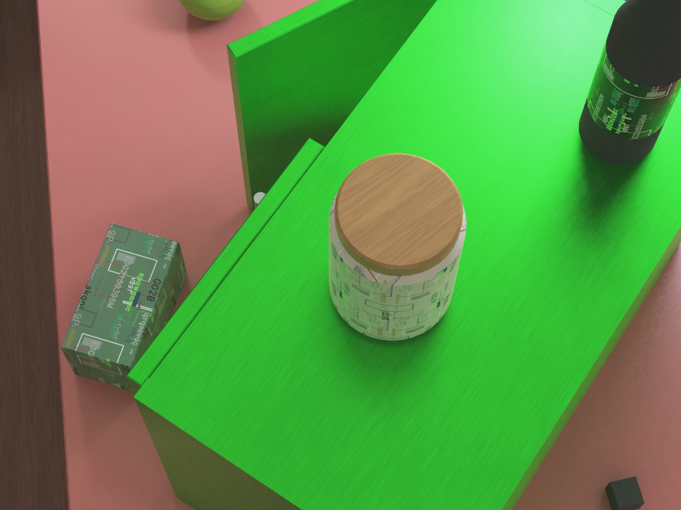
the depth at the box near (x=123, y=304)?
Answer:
123.8 centimetres.
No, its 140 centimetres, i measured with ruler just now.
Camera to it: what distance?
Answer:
140 centimetres.
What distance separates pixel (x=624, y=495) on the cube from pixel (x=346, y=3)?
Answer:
55.7 centimetres.
